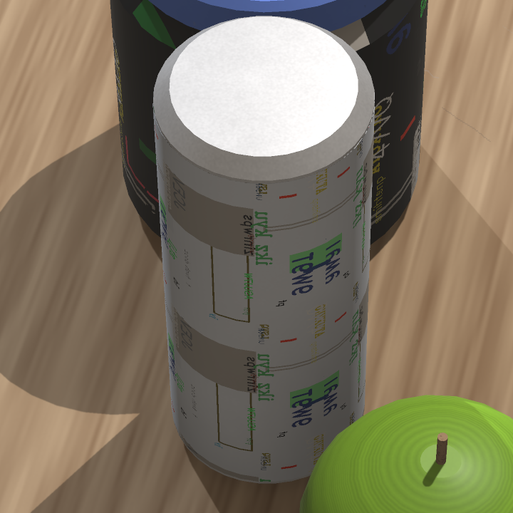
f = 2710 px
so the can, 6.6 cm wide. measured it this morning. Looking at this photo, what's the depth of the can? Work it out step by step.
True span ~ 6.6 cm (given)
Edges: (162, 250), (369, 250)
Apparent span = 369 - 162 = 207 px
Depth = focal length * true span / apparent span = 2710 * 6.6 / 207 = 86.4 cm
